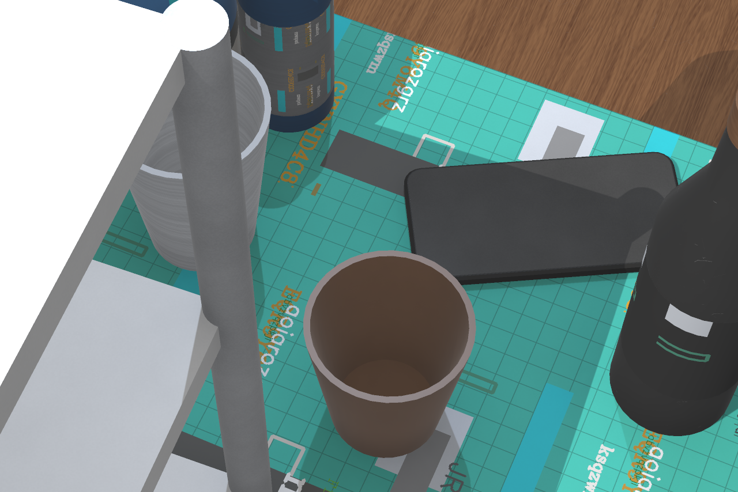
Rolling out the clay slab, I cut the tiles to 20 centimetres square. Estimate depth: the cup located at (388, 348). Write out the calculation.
Real size ≈ 7.4 cm
Endpoints: (304, 313), (456, 384)
Size in pixels = √((456 − 304)² + (384 − 313)²) = 168 px
Focal length ≈ 1670 px
Distance = focal length × real size / size in pixels = 1670 × 7.4 / 168 = 73.6 cm
